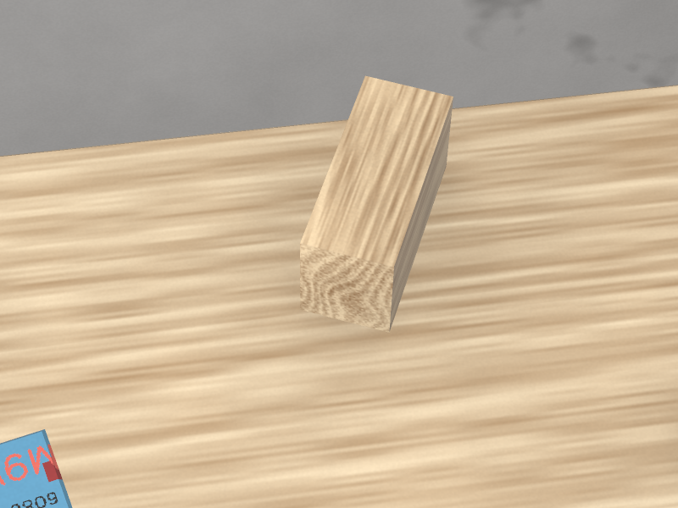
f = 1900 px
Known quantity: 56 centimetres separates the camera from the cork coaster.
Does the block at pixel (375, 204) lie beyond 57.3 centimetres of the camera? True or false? false
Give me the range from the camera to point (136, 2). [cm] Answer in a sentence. The camera sees point (136, 2) at a depth of 54.5 centimetres.
